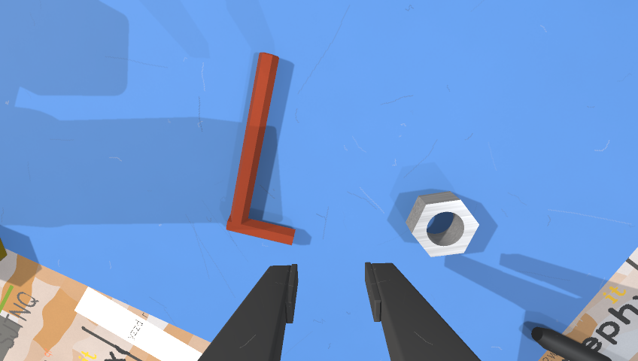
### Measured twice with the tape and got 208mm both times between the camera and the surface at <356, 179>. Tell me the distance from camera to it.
I'll go with the given 208mm.

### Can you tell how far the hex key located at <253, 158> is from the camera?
The camera is 197mm from the hex key located at <253, 158>.

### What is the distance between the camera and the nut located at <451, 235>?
That's 205mm.

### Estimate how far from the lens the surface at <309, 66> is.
That's 192mm.

